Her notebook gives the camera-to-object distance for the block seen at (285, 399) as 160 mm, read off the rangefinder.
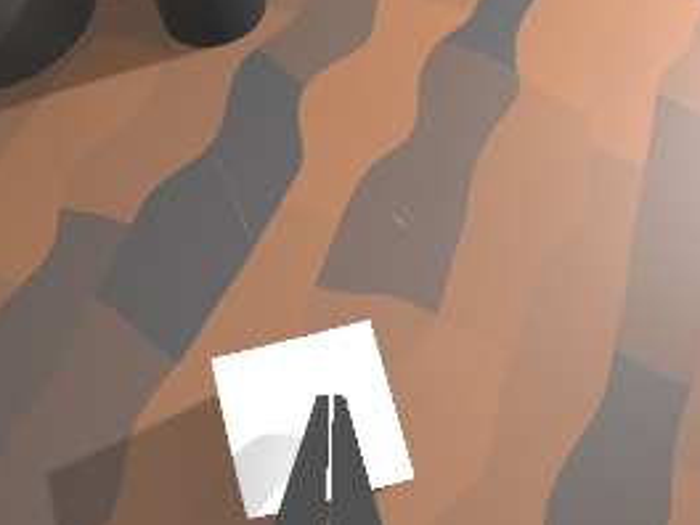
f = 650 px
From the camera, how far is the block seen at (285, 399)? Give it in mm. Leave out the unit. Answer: 160
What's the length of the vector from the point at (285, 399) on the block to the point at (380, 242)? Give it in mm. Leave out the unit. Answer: 76
